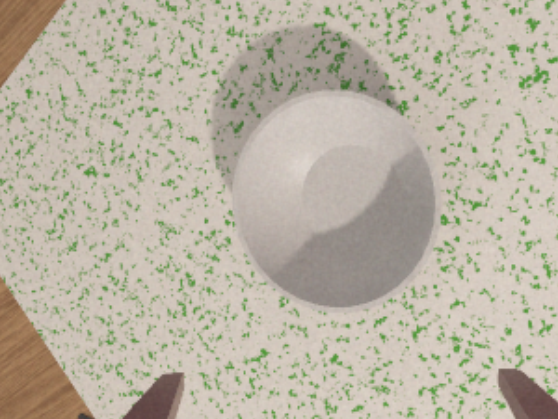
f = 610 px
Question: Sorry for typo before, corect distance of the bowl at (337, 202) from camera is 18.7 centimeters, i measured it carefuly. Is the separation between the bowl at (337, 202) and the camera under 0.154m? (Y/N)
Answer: N

